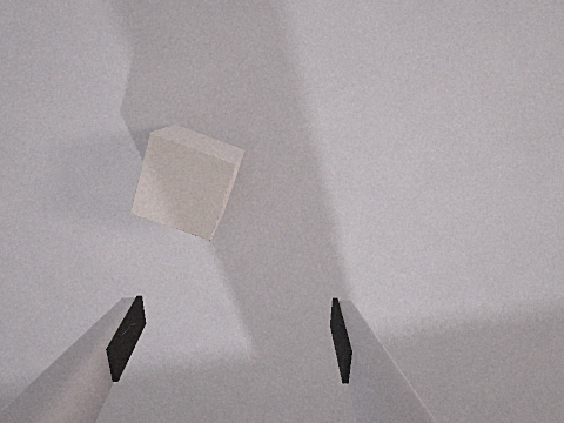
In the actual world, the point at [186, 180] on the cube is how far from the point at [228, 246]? 85 mm
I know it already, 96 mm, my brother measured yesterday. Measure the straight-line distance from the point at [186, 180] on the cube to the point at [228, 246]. 96 mm
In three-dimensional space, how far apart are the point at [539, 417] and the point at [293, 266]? 308 mm
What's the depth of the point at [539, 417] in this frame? 385 mm
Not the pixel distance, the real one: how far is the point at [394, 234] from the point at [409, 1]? 179 mm
